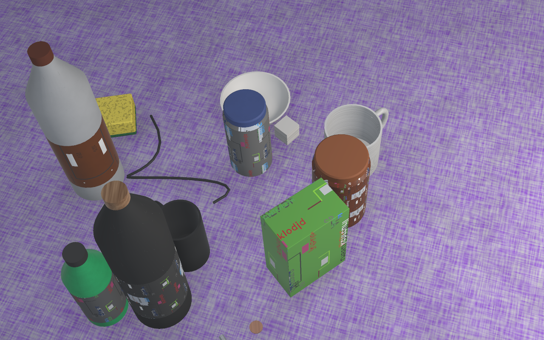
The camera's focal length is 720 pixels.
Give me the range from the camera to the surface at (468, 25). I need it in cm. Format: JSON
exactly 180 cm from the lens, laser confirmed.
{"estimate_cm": 180}

